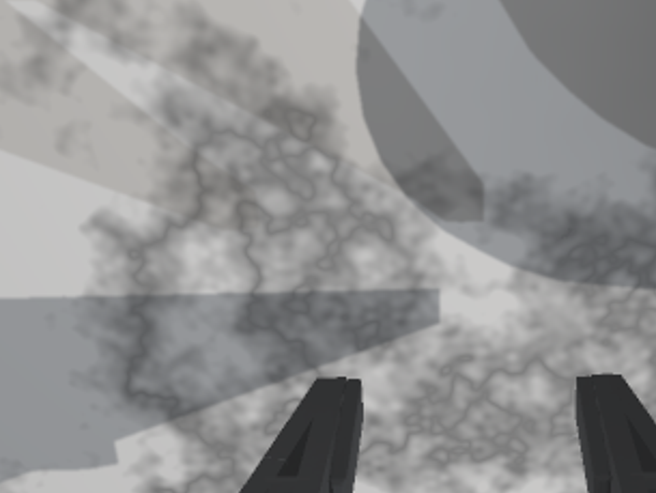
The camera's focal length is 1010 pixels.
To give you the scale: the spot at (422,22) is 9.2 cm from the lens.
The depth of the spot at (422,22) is 9.2 cm.
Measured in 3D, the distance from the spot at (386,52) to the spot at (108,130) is 2.8 cm.
